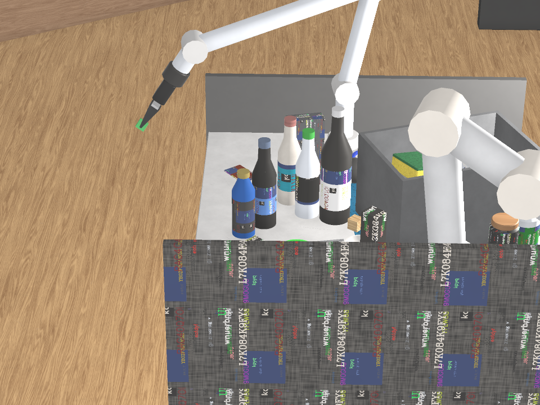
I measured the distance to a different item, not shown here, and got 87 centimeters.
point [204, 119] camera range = 590 centimeters.
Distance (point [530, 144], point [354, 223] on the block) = 46 centimeters.
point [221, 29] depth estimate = 367 centimeters.
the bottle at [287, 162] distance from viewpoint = 355 centimeters.
